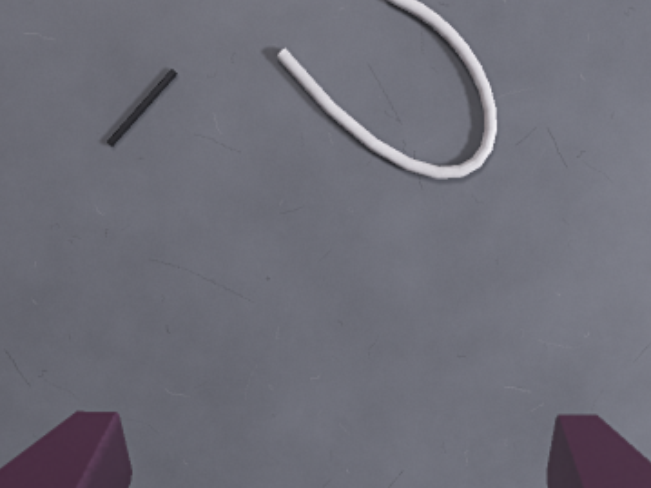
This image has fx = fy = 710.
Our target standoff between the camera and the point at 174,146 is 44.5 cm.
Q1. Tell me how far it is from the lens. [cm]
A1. 36.7 cm.

